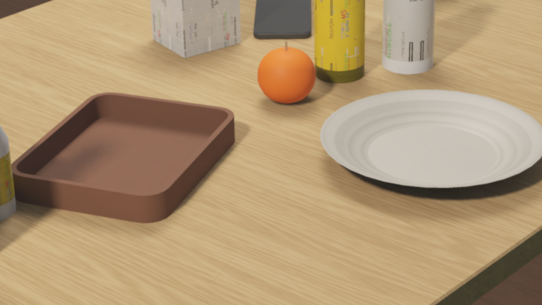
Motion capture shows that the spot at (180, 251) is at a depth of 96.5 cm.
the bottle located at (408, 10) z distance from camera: 120.7 cm
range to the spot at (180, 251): 96.5 cm
